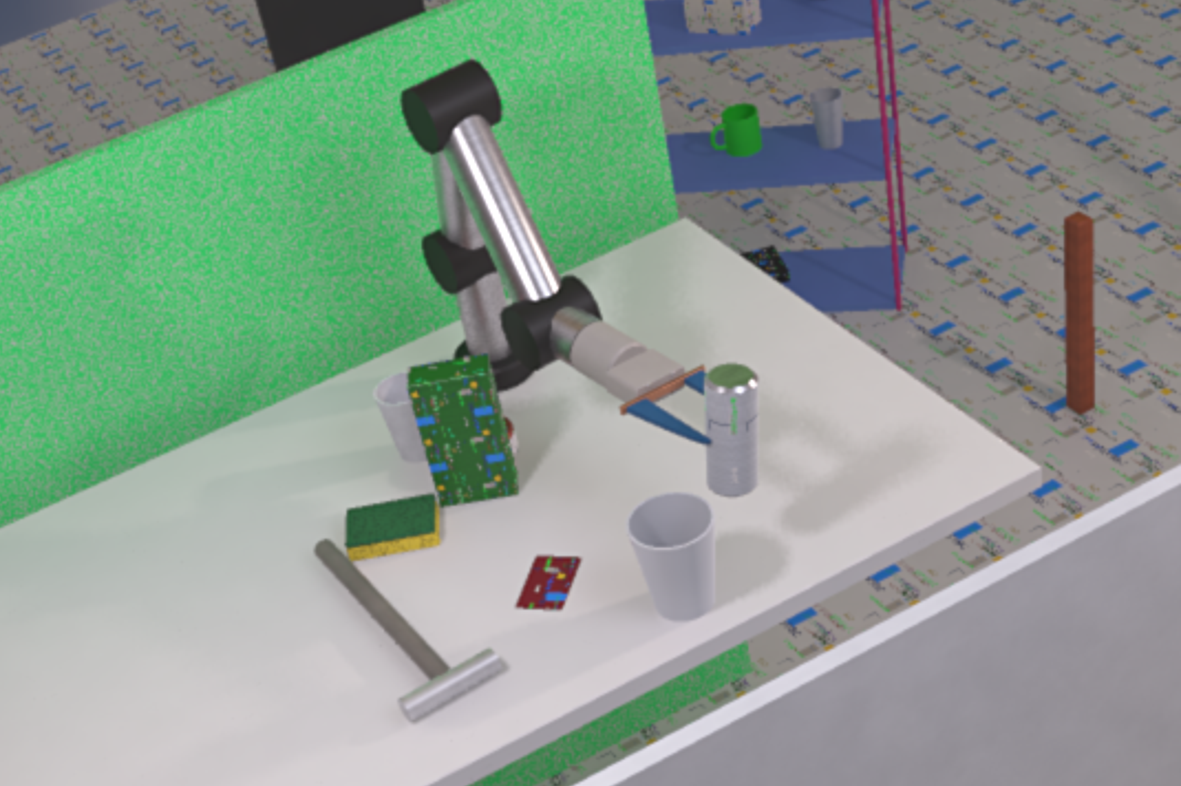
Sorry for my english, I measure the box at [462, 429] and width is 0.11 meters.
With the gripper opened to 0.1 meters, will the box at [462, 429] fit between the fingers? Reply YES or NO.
NO
